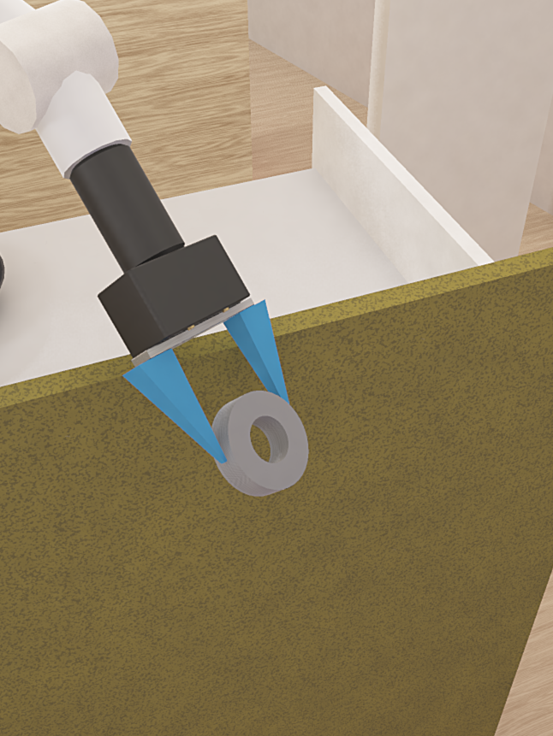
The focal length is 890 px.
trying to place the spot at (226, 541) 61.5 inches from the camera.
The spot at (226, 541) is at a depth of 30.3 inches.
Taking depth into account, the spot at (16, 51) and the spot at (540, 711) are 57.5 inches apart.
